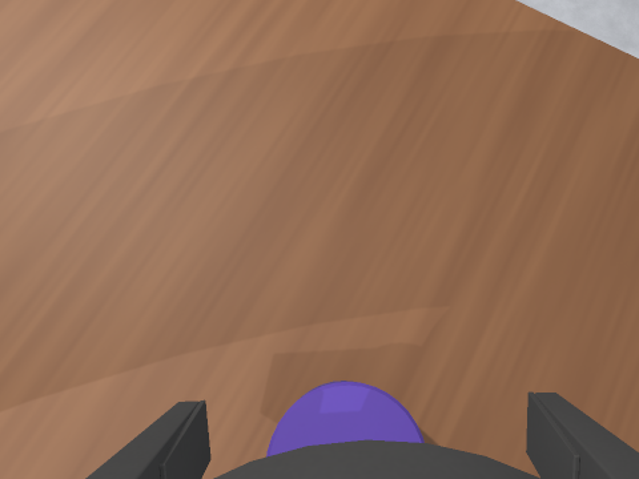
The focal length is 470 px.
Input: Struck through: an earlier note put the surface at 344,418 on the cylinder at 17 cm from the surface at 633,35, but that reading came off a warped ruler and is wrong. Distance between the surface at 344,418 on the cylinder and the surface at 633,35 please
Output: 133.2 cm
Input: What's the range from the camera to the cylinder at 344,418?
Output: 11.9 cm
